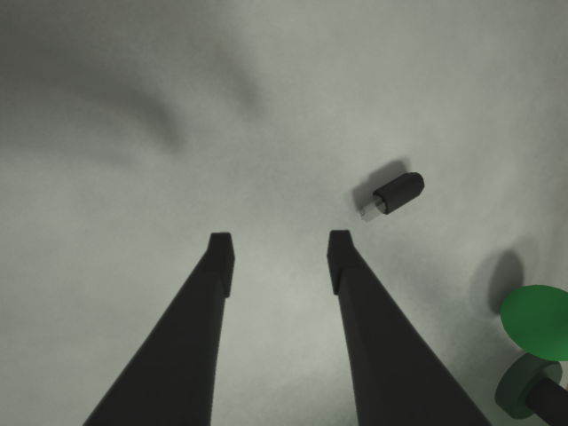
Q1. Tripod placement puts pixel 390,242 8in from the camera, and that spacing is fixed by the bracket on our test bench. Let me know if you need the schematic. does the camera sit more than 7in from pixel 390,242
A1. yes

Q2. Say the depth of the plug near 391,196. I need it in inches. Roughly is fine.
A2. That's 7in.

